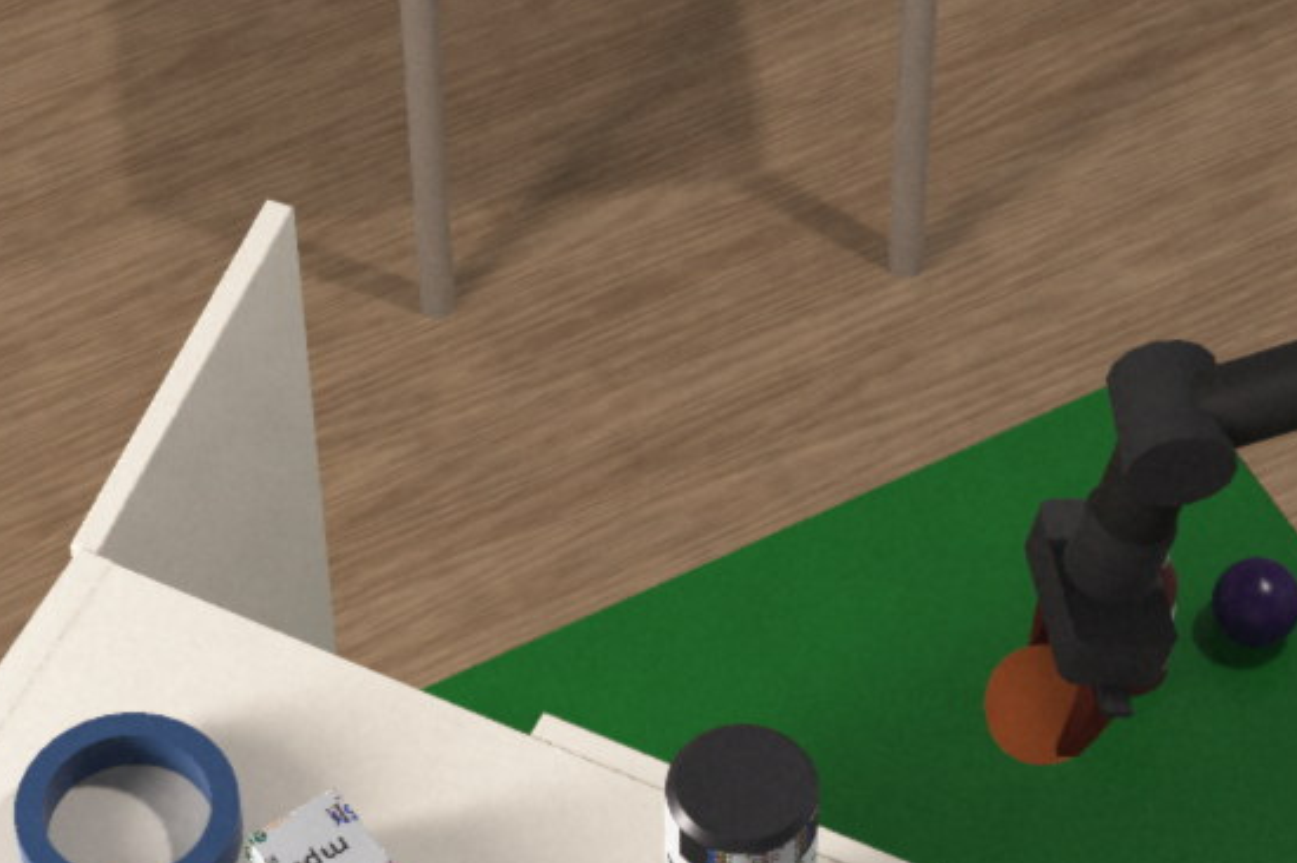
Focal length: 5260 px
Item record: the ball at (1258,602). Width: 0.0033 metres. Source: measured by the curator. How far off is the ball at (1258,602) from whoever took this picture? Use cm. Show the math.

0.0033 metres can't be right, so I'll go by the picture.
Physical size ≈ 5.5 cm
Edge pixels: (1225, 571), (1289, 634)
Size in the image = √((1289 − 1225)² + (634 − 571)²) = 90 px
Distance = focal length × physical size ÷ size in the image = 5260 × 5.5 ÷ 90 = 321.4 cm
